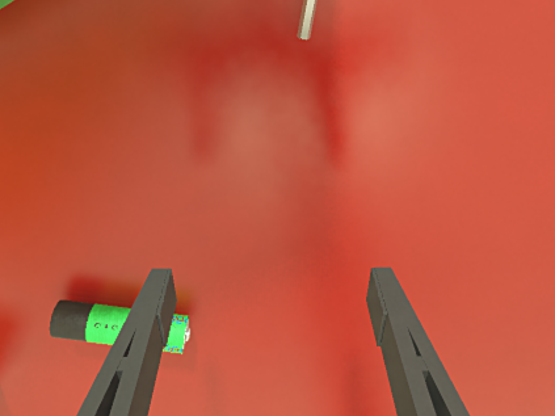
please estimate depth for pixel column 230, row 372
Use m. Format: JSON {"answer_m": 0.203}
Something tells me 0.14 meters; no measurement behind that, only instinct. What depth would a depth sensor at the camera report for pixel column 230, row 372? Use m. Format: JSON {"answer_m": 0.203}
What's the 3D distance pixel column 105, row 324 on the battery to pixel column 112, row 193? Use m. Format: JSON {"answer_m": 0.053}
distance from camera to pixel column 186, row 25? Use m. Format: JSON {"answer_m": 0.12}
